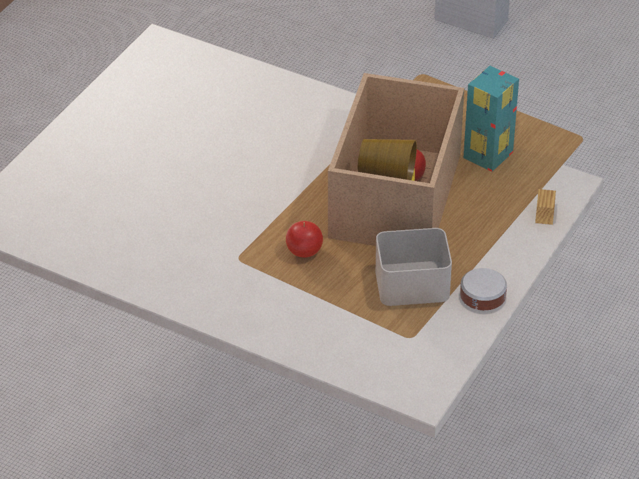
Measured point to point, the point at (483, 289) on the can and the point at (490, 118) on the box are 39 centimetres apart.
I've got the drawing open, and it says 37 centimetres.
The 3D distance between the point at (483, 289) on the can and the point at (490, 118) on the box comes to 37 centimetres.
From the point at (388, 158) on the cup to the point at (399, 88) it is 21 centimetres.
